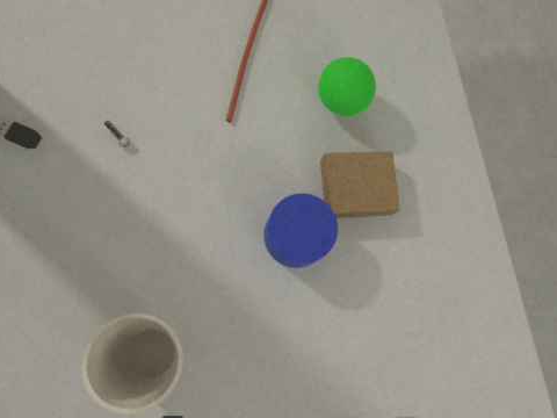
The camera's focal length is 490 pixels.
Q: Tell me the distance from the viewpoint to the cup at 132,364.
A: 42 centimetres
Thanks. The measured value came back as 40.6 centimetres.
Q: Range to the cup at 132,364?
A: 40.6 centimetres
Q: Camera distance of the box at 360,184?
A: 44.2 centimetres
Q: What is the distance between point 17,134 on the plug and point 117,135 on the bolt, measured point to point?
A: 8.1 centimetres
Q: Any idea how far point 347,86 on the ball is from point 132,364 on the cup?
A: 29.9 centimetres
